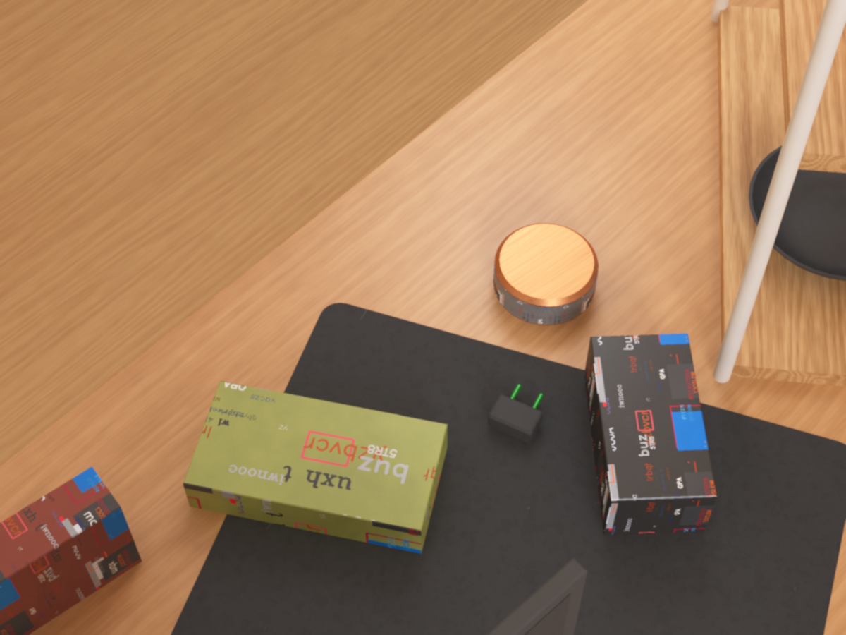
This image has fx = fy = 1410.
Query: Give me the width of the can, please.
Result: 3.3 inches
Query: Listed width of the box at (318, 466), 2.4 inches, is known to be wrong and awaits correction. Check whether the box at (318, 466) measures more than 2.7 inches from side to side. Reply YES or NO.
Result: YES
